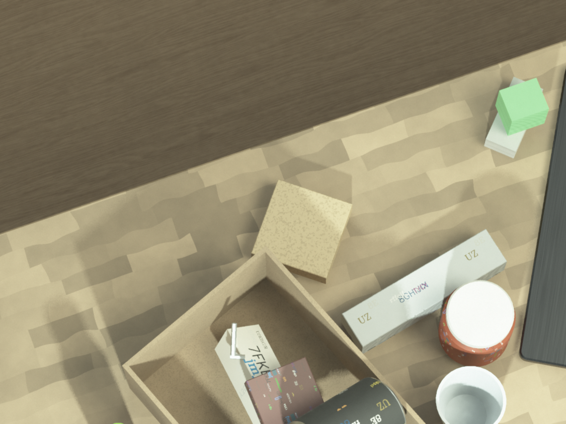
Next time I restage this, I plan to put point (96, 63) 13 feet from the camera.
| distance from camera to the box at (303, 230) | 9 feet. |
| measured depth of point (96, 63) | 12 feet. |
